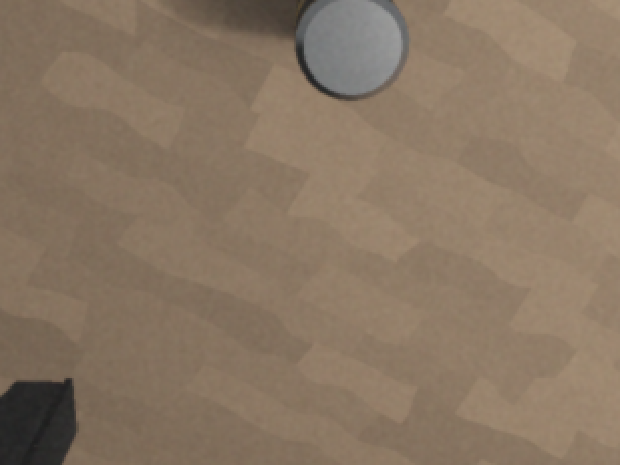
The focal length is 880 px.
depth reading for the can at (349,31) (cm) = 39
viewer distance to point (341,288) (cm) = 60
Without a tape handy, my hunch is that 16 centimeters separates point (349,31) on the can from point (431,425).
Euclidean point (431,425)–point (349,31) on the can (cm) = 34
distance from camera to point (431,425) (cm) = 64
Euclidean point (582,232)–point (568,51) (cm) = 12
